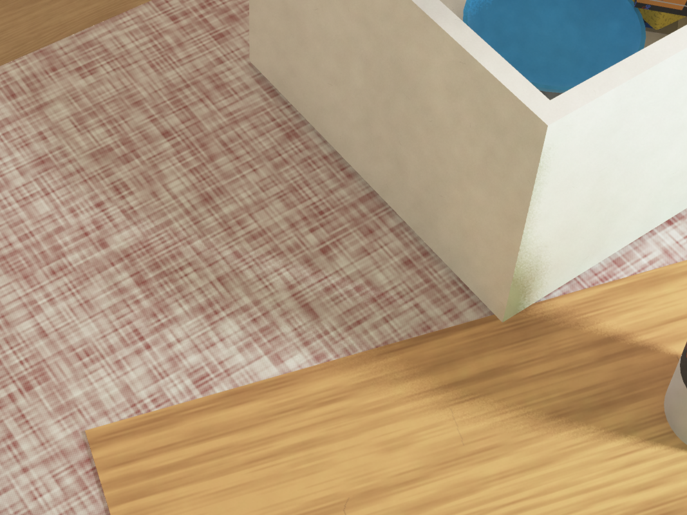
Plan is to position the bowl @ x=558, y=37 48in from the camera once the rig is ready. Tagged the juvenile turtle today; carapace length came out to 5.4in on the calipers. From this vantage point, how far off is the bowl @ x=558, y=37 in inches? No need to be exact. 39in.
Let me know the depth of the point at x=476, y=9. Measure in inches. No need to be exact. 39in.
